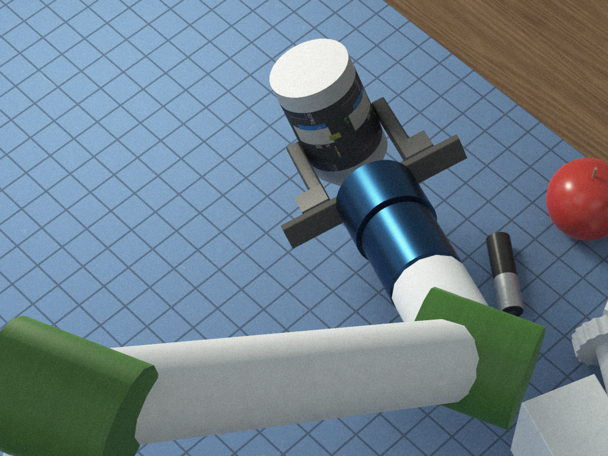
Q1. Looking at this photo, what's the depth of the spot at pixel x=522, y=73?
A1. It's roughly 247.7 cm from the lens.

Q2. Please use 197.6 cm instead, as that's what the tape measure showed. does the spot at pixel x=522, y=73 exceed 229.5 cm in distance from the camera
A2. no

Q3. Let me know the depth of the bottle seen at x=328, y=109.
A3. It's 100.1 cm away.

